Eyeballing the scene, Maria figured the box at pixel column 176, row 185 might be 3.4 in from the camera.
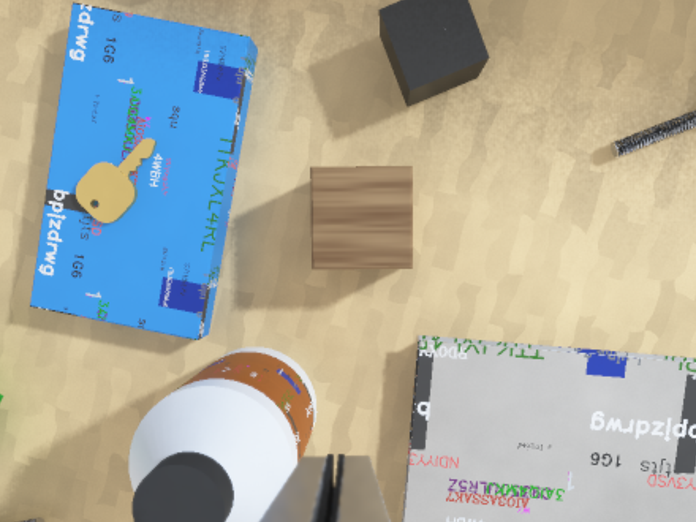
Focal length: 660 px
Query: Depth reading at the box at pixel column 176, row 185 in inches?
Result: I'd estimate 12.2 in.
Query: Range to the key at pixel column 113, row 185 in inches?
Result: Around 12.1 in.
